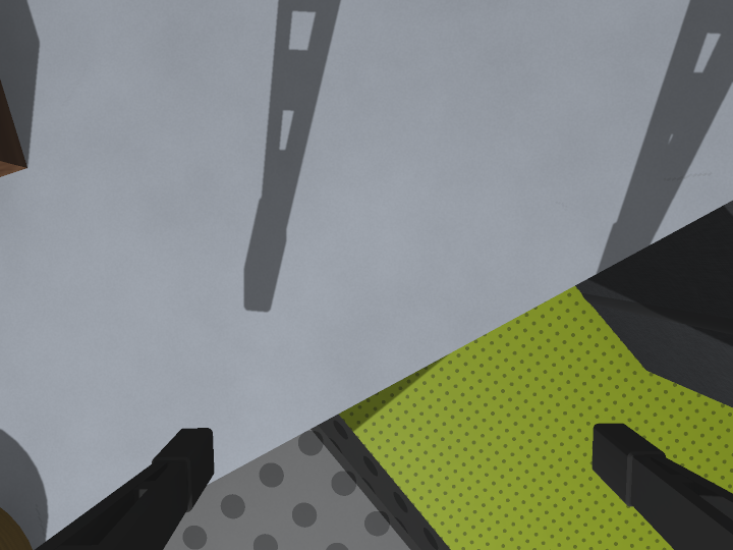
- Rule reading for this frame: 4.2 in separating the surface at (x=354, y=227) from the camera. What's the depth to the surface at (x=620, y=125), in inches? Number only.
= 4
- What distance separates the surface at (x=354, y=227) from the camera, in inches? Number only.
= 4.2
